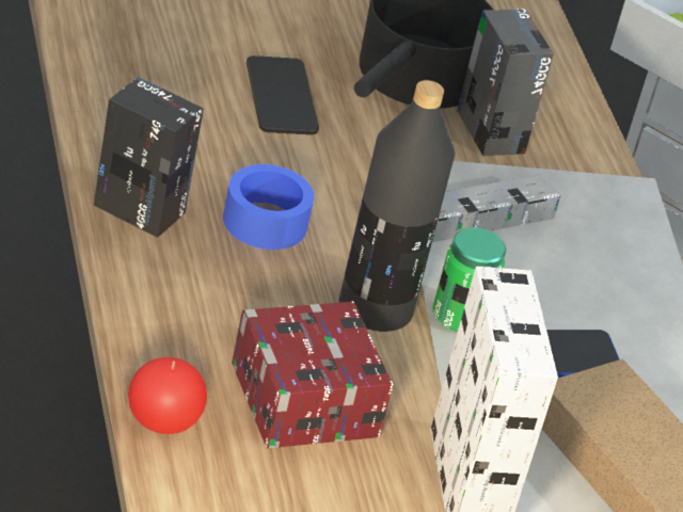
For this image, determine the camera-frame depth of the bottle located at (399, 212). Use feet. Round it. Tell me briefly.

The depth of the bottle located at (399, 212) is 8 feet.

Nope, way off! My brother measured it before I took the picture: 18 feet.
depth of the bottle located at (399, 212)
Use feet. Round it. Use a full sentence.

The distance between the lens and the bottle located at (399, 212) is 18 feet.

